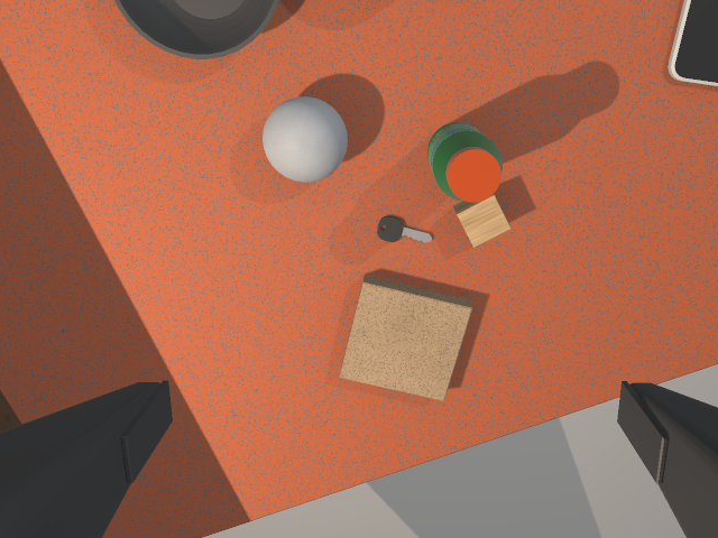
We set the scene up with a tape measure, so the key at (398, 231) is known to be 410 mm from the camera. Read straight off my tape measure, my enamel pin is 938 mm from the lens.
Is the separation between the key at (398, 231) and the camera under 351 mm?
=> No.
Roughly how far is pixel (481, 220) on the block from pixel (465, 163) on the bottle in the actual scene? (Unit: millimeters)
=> 84 mm.
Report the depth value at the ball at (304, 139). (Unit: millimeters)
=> 351 mm.
